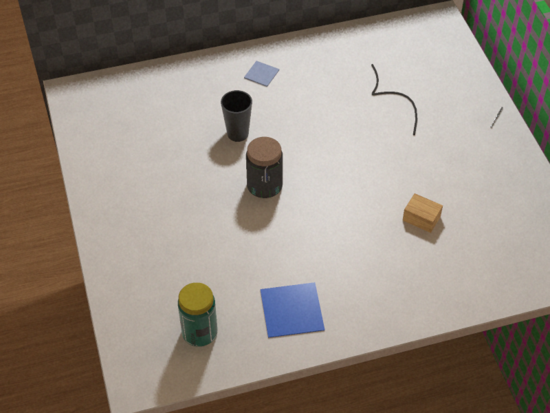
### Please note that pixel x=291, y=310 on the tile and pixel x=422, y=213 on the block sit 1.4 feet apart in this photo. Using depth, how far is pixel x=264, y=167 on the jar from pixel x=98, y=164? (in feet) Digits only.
1.6

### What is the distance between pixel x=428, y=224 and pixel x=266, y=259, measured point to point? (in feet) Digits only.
1.4

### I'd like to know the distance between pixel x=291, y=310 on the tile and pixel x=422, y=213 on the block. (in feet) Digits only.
1.4

